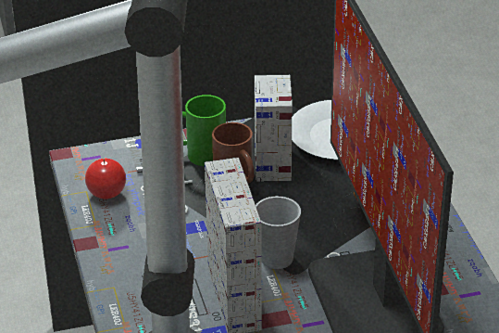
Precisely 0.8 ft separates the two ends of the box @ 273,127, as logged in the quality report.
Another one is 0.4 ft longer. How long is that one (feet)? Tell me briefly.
Going by the figure you gave, it's 1.2 ft.

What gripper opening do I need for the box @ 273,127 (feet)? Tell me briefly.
Edge to edge, the box @ 273,127 spans 0.3 ft.

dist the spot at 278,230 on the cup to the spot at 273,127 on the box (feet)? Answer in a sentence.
The spot at 278,230 on the cup and the spot at 273,127 on the box are 1.1 ft apart.

